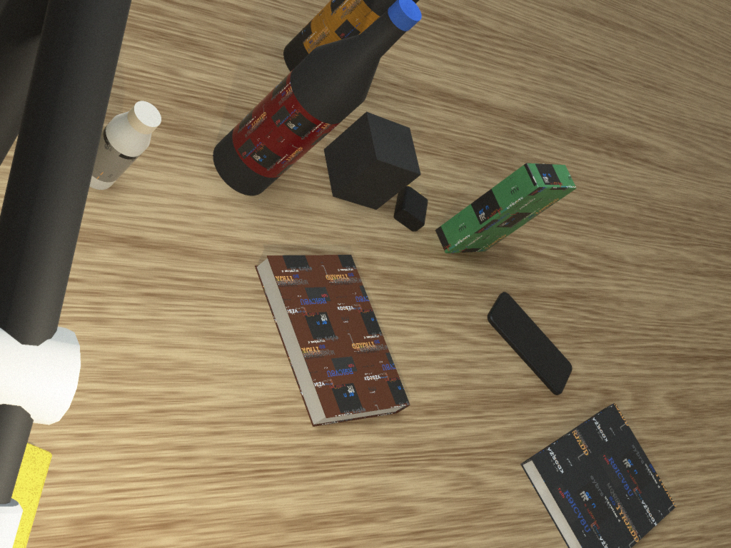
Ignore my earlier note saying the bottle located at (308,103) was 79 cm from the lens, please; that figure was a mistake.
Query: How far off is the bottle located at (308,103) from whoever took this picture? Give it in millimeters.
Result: around 1177 millimeters
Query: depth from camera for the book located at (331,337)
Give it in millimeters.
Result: around 1229 millimeters
